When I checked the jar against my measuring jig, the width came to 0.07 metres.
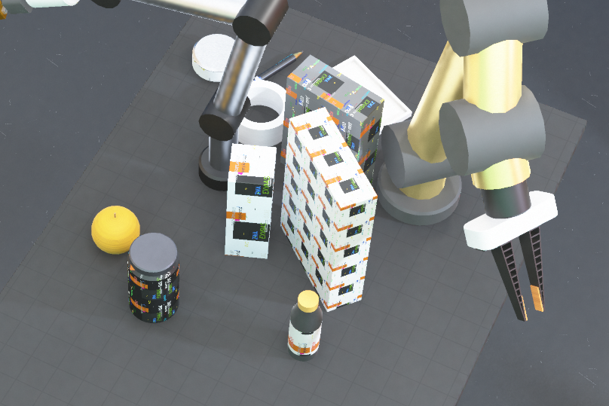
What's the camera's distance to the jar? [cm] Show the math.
True size = 7.0 cm (given)
Opposite edges: (128, 277), (179, 277)
Apparent size = 179 - 128 = 51 px
Focal length ≈ 1710 px
Depth = focal length * true size / apparent size = 1710 * 7.0 / 51 = 234.7 cm
